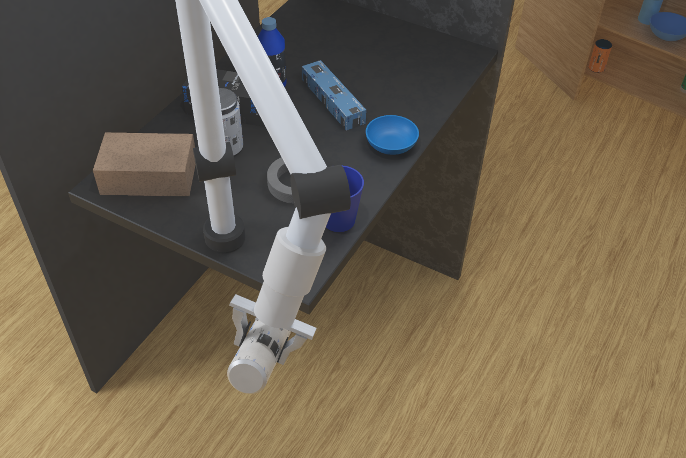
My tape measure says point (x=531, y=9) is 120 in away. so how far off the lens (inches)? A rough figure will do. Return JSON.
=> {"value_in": 120}
